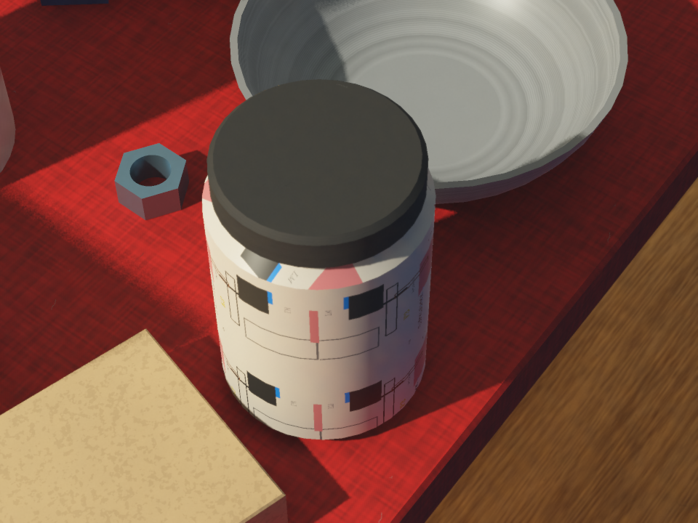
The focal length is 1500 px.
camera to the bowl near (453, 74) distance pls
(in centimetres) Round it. 64 centimetres
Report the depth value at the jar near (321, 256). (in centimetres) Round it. 45 centimetres
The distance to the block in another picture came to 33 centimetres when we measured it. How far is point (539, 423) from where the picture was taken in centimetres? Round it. 143 centimetres
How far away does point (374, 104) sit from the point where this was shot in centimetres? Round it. 48 centimetres
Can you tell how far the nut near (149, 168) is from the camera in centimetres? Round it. 61 centimetres
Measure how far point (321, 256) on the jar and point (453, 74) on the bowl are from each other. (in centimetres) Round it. 21 centimetres
